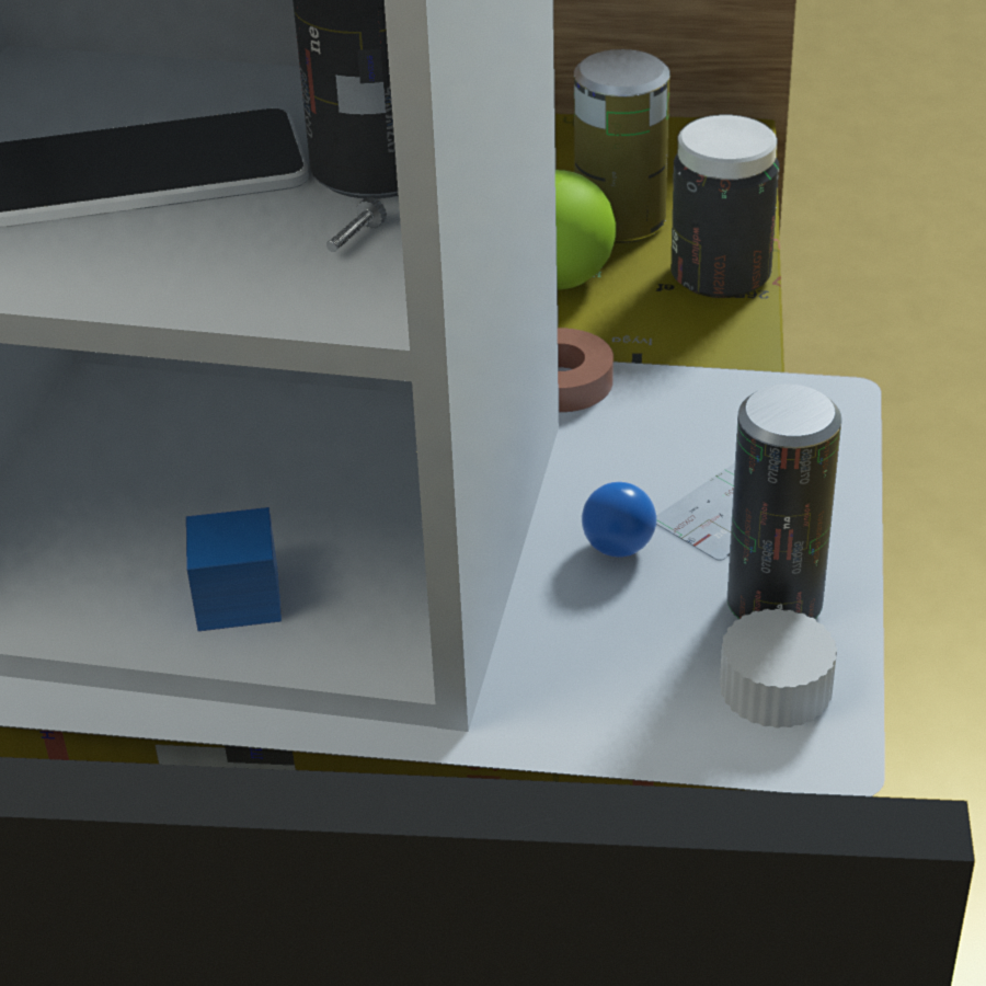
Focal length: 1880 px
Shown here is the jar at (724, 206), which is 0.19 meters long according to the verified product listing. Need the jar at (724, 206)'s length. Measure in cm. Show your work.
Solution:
Physical size = 19.0 cm (your figure)
Answer: 19.0 cm
